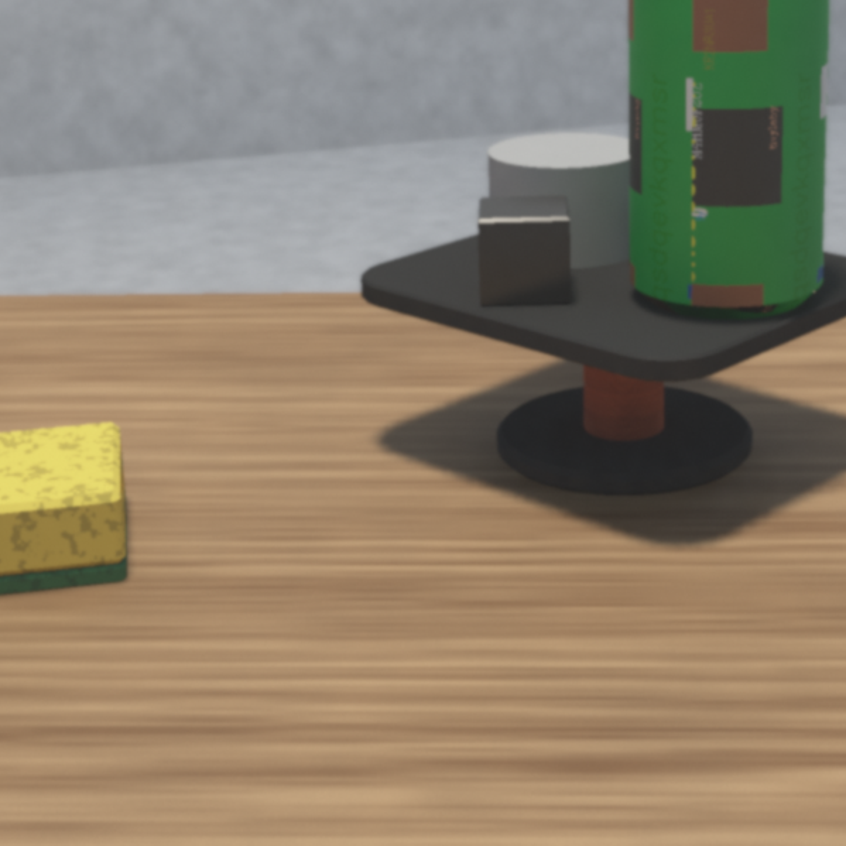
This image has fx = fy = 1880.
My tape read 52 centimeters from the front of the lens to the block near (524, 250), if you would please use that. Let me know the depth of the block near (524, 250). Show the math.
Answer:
Distance from the camera = 52.0 cm (given)
So the depth is 52.0 cm.
